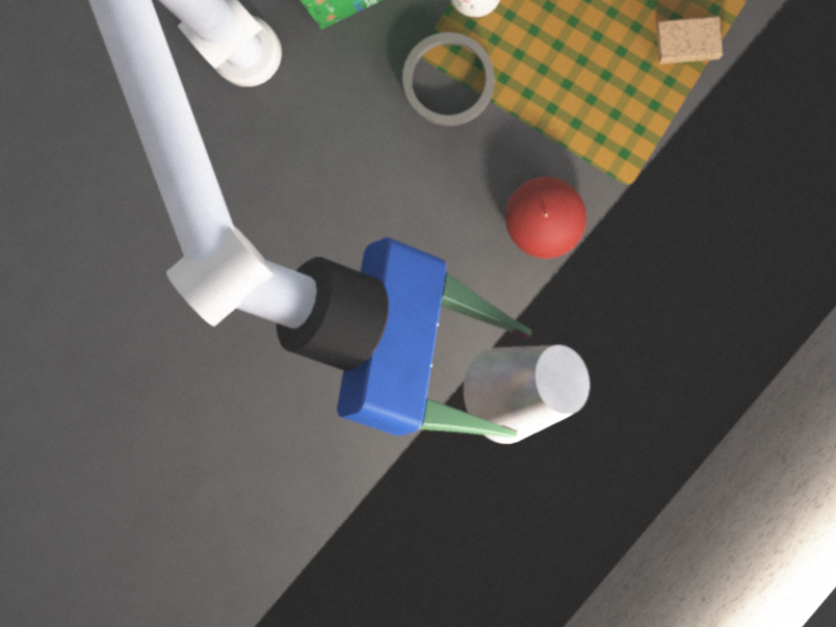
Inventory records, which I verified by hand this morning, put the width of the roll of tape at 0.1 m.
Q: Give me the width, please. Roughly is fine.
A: 0.1 m
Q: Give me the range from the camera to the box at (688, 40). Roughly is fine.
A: 1.9 m
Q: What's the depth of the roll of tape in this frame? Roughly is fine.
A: 1.9 m
